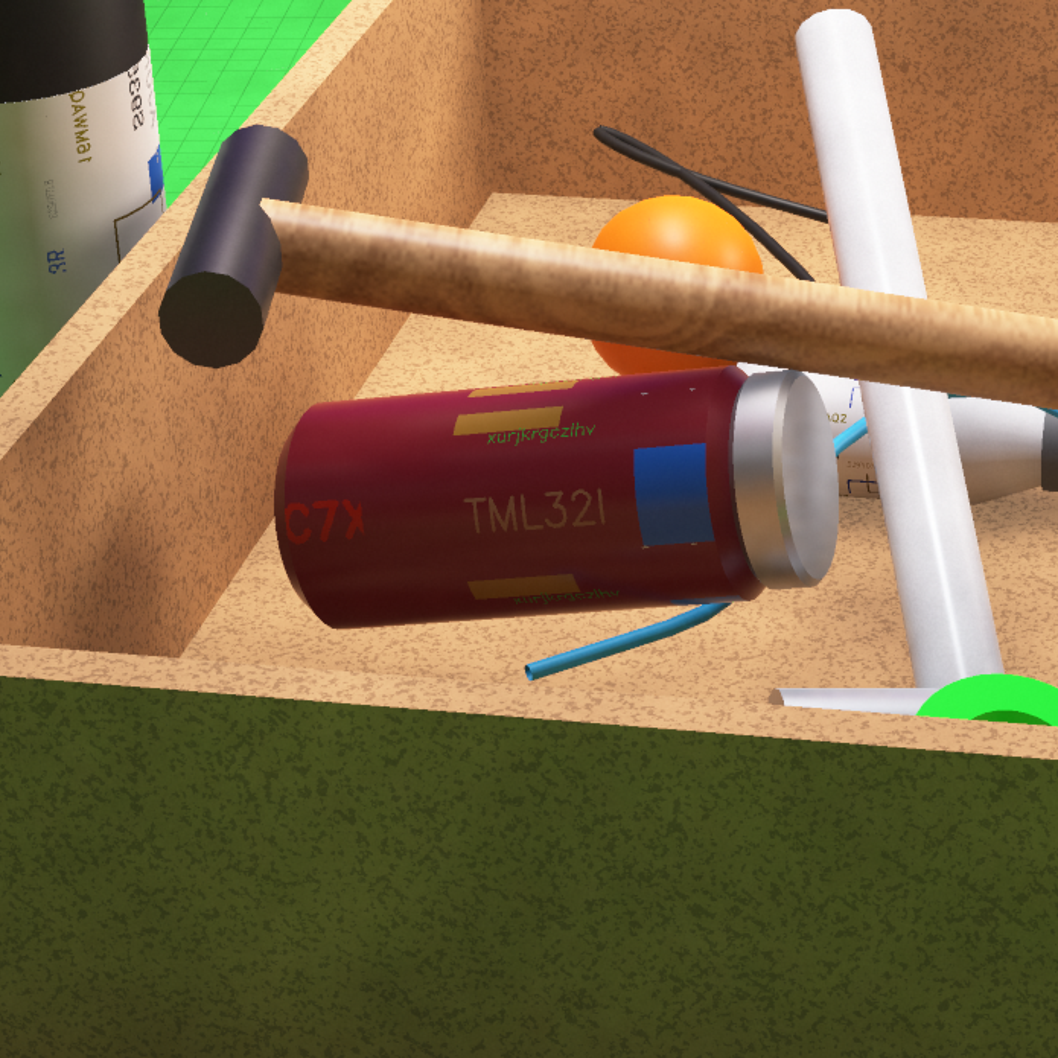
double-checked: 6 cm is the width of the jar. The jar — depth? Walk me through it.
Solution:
True span = 6.0 cm (from the question)
Edge pixels: (545, 382), (566, 612)
Apparent span = sqrt((566 - 545)**2 + (612 - 382)**2) = 231 px
Focal length ~ 3410 px
Depth = focal length * true span / apparent span = 3410 * 6.0 / 231 = 88.6 cm
